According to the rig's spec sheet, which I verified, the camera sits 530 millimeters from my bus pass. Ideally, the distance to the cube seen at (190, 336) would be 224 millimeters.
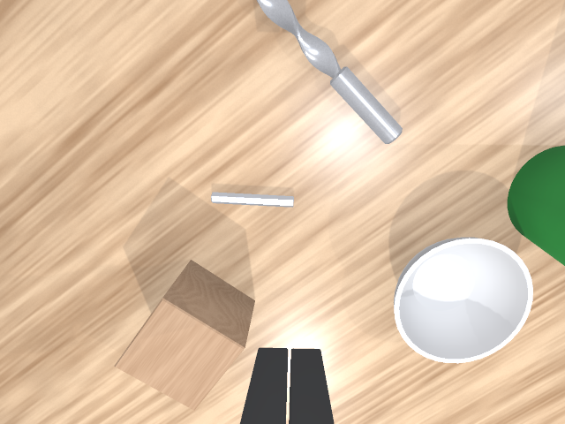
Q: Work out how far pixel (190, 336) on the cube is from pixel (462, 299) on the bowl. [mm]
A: 174 millimeters
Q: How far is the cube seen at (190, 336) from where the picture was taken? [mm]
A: 181 millimeters
